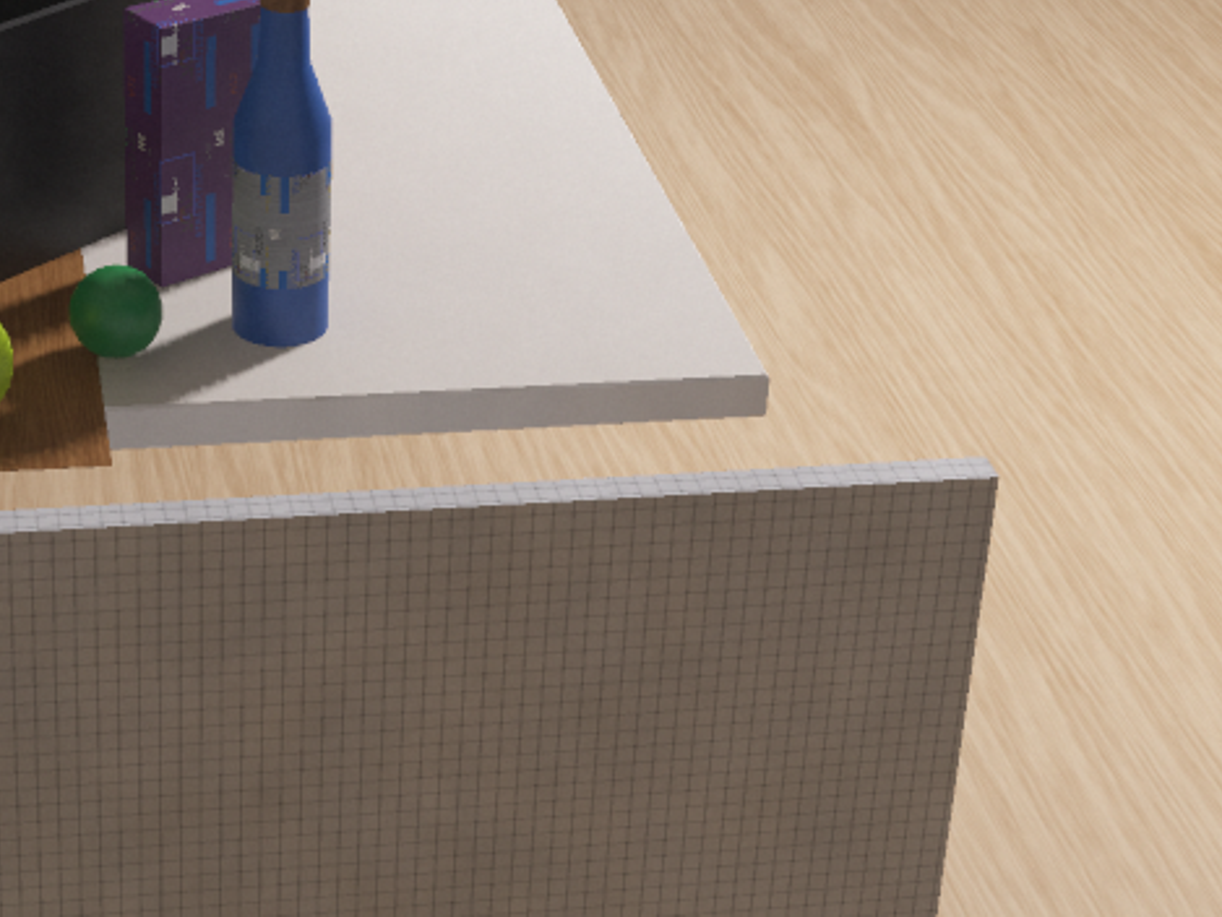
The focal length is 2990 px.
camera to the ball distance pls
Close to 5.8 feet.

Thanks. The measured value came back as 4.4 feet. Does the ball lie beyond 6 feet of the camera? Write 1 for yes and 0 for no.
0

